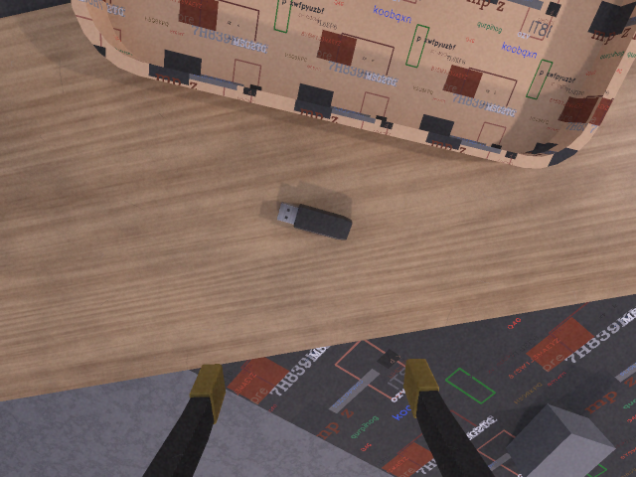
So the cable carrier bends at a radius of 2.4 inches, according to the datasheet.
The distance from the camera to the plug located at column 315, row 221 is 8.3 inches.
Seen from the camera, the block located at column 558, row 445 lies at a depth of 10.7 inches.
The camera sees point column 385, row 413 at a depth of 11.5 inches.
